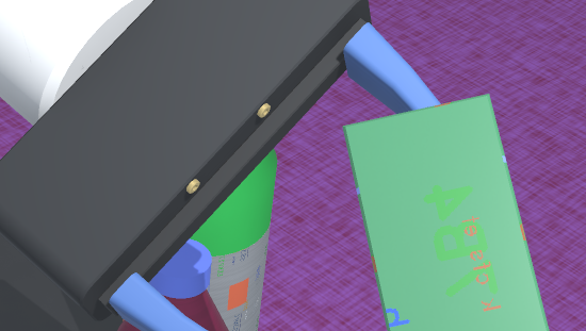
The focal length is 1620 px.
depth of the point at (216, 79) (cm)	52.6
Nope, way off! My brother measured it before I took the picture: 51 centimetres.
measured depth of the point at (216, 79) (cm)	51
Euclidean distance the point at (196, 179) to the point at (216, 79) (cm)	3.3
